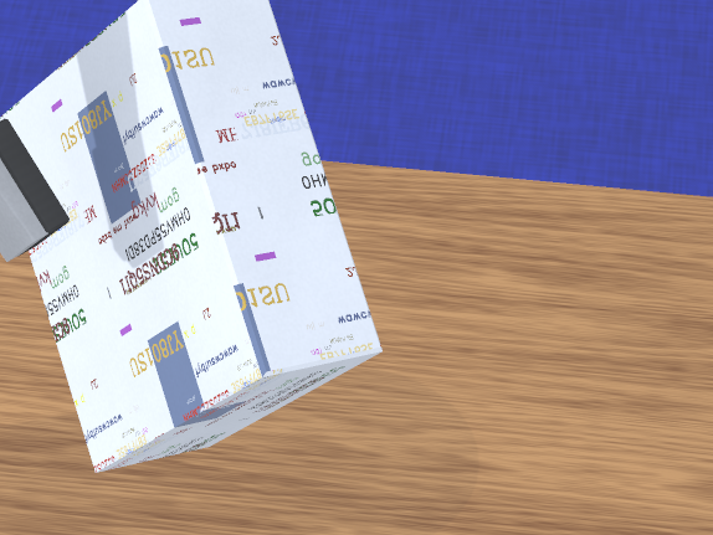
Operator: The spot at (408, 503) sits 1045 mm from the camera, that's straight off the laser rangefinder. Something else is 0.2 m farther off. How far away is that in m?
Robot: 1.245 m.
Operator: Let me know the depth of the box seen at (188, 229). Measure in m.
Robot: Around 0.602 m.
